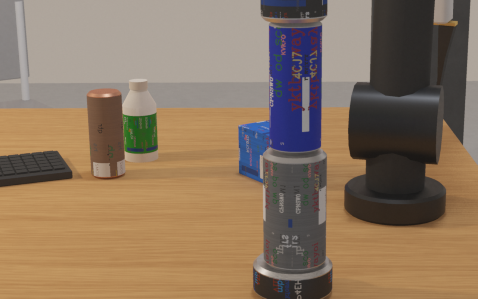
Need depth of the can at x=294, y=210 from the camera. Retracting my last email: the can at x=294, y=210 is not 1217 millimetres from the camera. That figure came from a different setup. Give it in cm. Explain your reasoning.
Actual size ~ 12.2 cm
Edge pixels: (293, 271), (294, 156)
Size in the image = sqrt((294 - 293)**2 + (271 - 156)**2) = 115 px
Focal length ~ 890 px
Distance from the camera = focal length * actual size / size in the image = 890 * 12.2 / 115 = 94.4 cm
